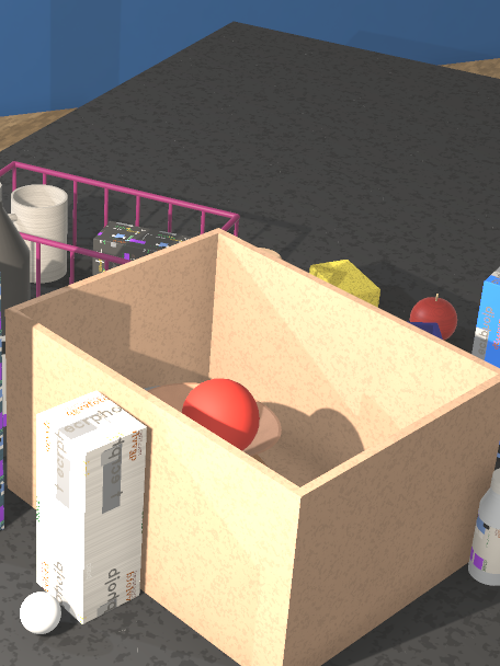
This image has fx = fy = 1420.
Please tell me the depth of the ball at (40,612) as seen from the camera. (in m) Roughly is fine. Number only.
1.3
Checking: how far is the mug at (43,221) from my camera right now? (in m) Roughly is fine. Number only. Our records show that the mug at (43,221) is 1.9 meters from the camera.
1.9
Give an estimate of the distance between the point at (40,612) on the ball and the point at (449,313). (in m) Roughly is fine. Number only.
0.8
